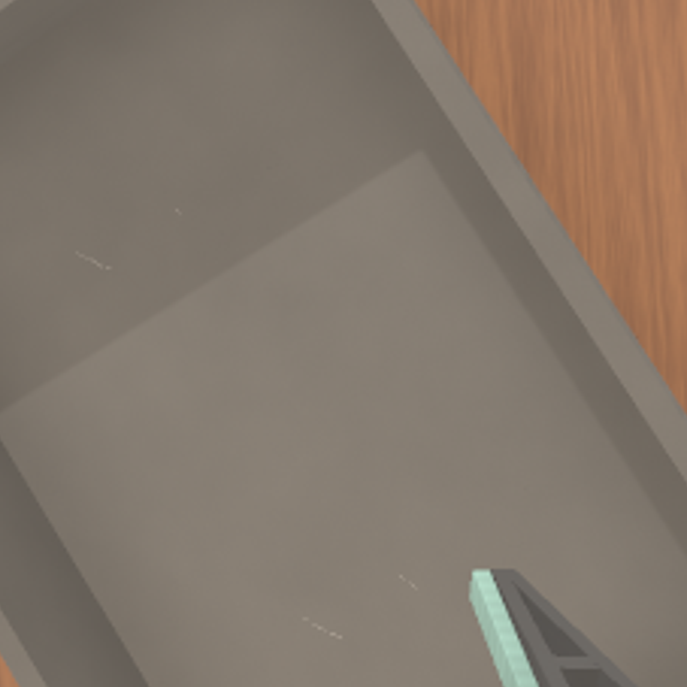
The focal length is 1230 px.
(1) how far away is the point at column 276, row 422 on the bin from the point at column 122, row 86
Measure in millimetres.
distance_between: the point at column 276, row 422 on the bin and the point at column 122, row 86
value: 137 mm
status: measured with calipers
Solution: 137 mm
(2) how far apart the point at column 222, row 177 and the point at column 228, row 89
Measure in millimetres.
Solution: ~32 mm
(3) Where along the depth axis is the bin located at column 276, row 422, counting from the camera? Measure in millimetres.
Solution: ~463 mm
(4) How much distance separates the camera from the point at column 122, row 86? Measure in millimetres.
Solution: ~444 mm
